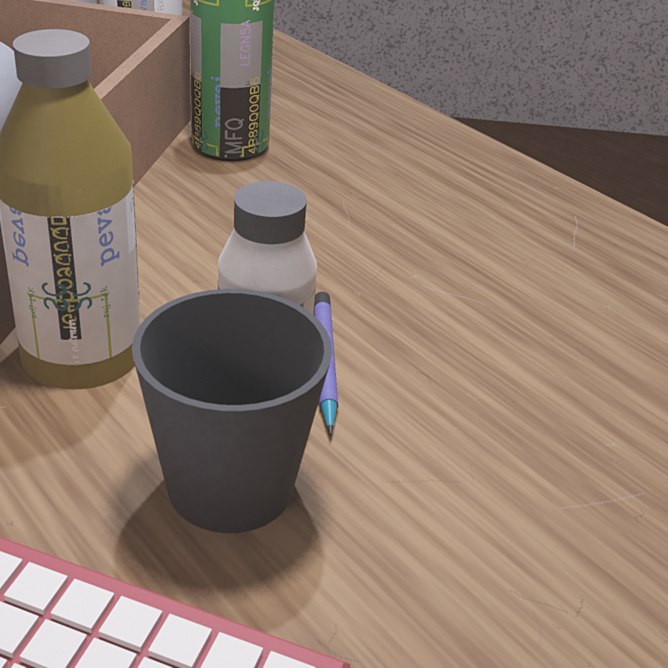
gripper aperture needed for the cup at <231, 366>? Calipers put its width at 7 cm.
7 cm
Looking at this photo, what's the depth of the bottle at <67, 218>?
42 cm
